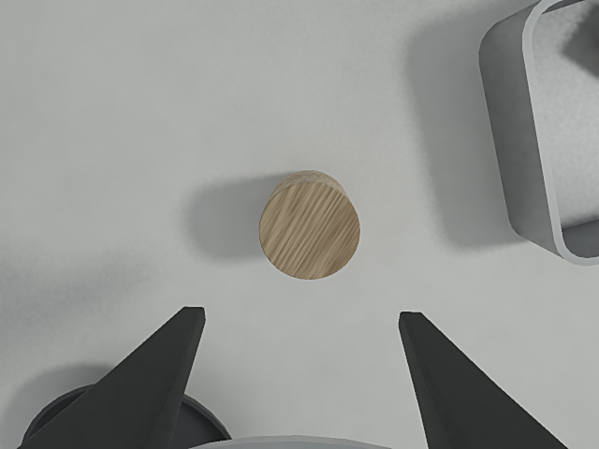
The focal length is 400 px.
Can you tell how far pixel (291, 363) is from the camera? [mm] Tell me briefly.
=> 284 mm, roughly.
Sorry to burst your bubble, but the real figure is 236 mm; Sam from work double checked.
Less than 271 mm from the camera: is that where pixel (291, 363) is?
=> yes
